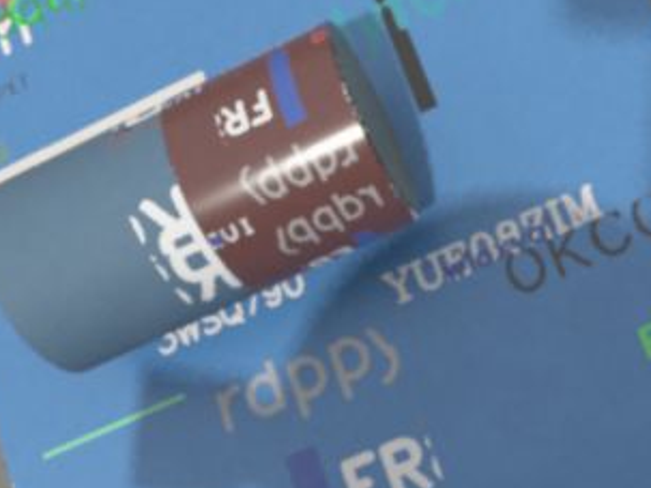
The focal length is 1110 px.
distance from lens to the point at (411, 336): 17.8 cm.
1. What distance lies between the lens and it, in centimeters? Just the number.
17.8
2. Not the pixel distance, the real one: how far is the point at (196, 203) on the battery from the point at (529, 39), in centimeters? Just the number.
6.3
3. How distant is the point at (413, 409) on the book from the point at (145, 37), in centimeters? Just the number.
8.5
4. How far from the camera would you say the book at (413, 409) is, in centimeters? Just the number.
17.5
